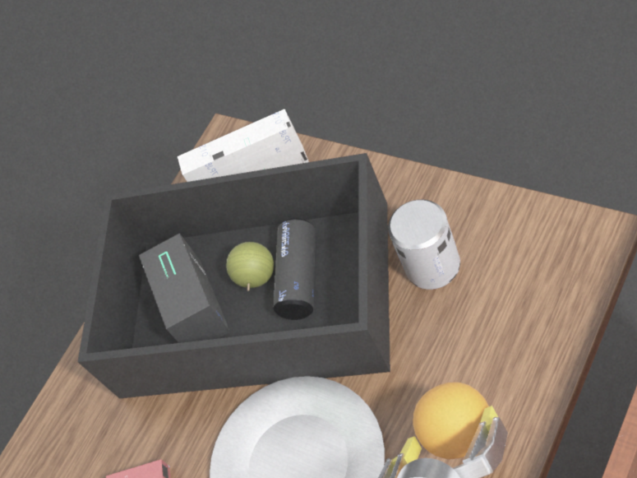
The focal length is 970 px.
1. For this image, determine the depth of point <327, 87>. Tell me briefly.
Depth: 2.41 metres.
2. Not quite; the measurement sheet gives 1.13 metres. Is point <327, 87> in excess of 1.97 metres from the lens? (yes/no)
no
